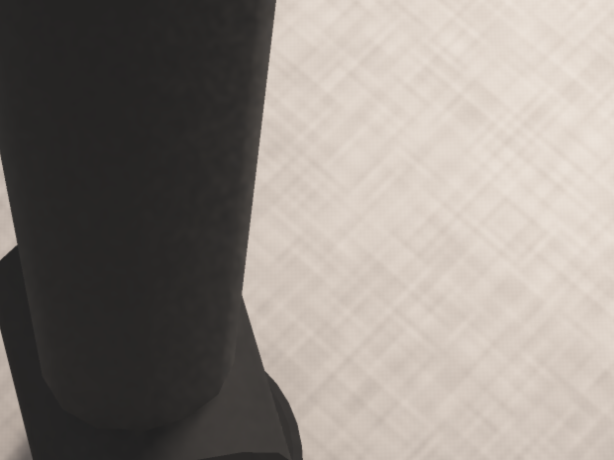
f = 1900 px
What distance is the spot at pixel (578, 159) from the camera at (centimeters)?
The camera depth at the spot at pixel (578, 159) is 91.6 centimeters.

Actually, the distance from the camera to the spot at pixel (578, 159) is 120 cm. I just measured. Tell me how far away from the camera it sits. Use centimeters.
The camera depth at the spot at pixel (578, 159) is 120 centimeters.

